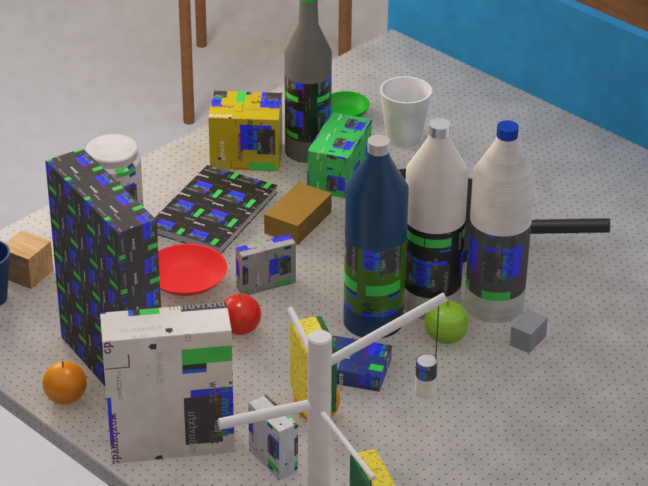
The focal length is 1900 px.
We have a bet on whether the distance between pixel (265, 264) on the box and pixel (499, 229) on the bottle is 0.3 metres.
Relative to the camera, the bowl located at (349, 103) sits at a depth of 3.2 metres.
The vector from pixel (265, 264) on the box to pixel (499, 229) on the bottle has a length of 0.4 metres.
